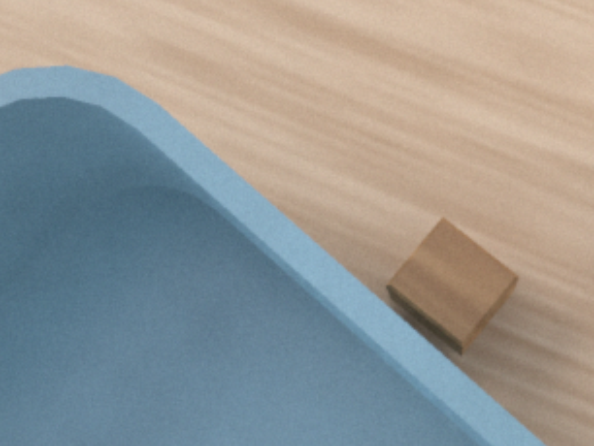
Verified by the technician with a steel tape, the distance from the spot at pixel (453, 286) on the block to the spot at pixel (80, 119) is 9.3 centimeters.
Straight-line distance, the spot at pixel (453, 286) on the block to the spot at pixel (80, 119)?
9.3 centimeters
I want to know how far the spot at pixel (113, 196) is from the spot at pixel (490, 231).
10.2 centimeters
